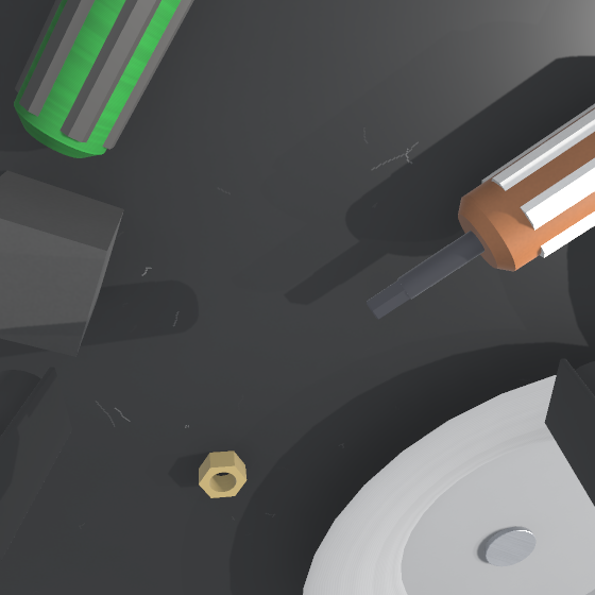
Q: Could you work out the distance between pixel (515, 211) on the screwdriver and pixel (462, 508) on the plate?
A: 12 centimeters
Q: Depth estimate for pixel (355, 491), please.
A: 18.7 centimeters
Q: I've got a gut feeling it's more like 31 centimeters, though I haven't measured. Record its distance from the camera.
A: 18.7 centimeters
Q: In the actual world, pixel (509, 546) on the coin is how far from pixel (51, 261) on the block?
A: 19.3 centimeters
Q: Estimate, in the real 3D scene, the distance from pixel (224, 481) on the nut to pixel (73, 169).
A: 10.5 centimeters
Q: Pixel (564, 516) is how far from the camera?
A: 20.6 centimeters
